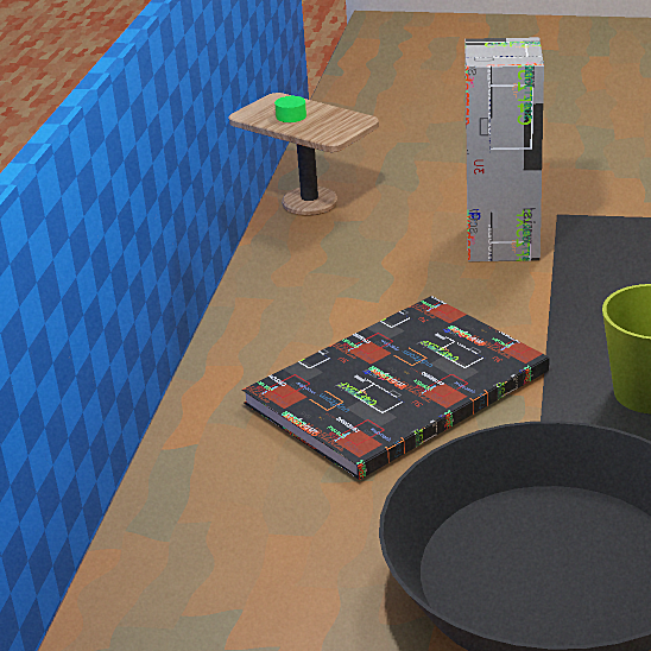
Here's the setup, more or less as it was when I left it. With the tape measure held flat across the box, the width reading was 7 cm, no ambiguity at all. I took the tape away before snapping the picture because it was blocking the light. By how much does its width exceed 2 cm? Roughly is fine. 5 cm
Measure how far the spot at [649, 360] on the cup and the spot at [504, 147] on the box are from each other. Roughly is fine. 30 cm
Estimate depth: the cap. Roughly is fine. 139 cm
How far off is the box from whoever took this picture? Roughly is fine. 129 cm
